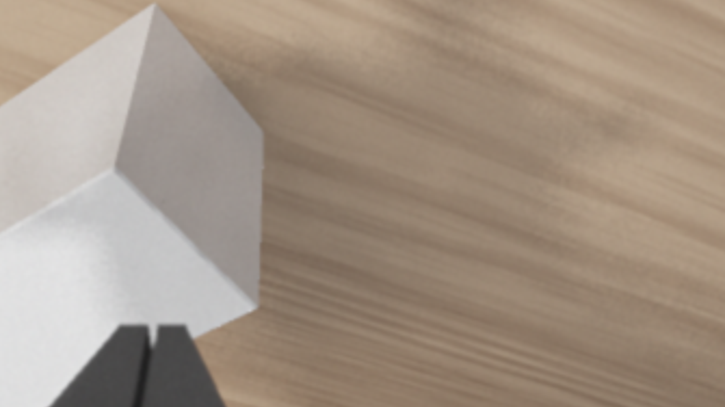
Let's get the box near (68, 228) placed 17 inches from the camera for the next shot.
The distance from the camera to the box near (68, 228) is 8 inches.
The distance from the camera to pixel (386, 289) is 13 inches.
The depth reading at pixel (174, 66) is 10 inches.
